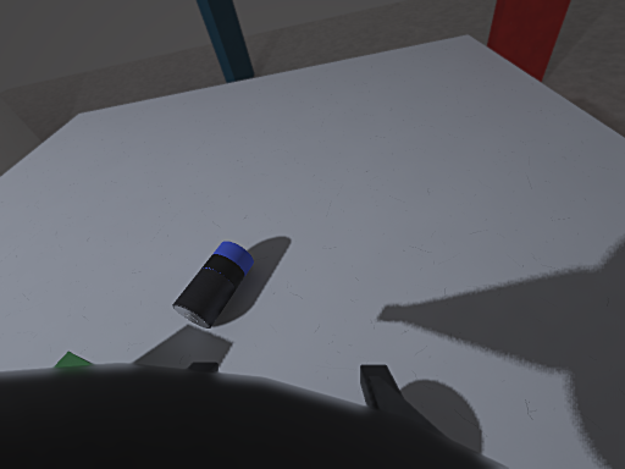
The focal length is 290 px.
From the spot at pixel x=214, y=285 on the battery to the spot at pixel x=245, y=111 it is 0.308 m.
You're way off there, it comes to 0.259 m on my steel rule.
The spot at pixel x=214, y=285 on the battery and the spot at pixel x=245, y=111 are 0.259 m apart.
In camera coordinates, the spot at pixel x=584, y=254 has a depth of 0.142 m.
